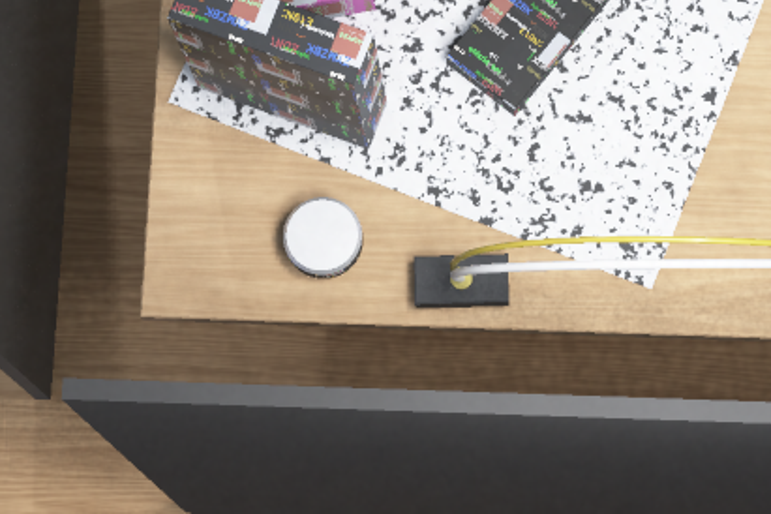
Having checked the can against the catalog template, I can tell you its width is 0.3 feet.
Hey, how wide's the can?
0.3 feet.
